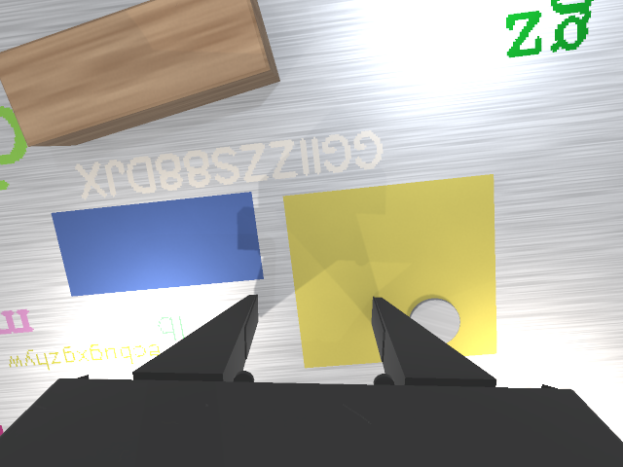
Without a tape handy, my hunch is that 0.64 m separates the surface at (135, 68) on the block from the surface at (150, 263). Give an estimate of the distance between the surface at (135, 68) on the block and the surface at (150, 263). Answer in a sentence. The surface at (135, 68) on the block and the surface at (150, 263) are 0.075 m apart.
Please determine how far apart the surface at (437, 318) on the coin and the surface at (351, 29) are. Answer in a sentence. The distance from the surface at (437, 318) on the coin to the surface at (351, 29) is 0.112 m.
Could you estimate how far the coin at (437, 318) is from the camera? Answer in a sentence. The distance between the lens and the coin at (437, 318) is 0.166 m.
